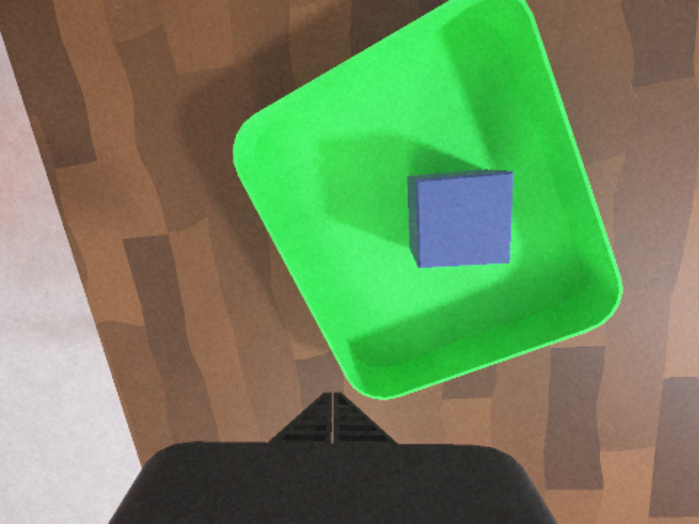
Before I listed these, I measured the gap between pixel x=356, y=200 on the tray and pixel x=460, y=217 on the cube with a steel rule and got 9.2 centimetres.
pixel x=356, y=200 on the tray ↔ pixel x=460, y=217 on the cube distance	9.2 centimetres
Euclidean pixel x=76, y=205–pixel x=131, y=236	5.7 centimetres
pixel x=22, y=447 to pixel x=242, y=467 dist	208.8 centimetres
